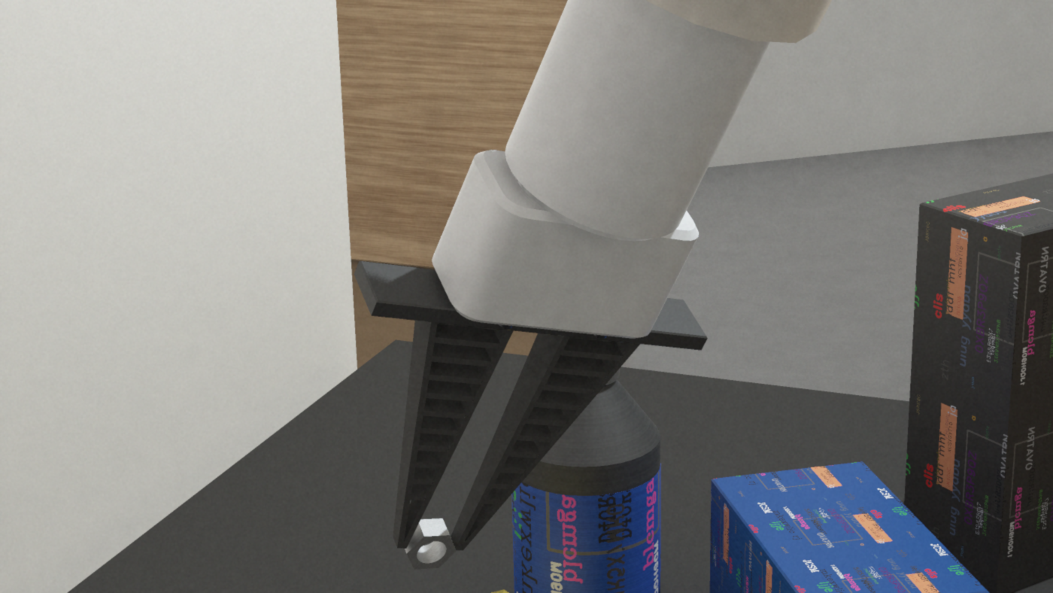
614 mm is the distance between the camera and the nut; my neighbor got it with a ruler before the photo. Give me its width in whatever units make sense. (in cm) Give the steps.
Distance ≈ 61.4 cm (from the question)
Opposite edges: (407, 553), (449, 535)
Apparent size = √((449 − 407)² + (553 − 535)²) = 46 px
Focal length ≈ 1780 px
Actual size = distance × apparent size ÷ focal length = 61.4 × 46 ÷ 1780 = 1.6 cm
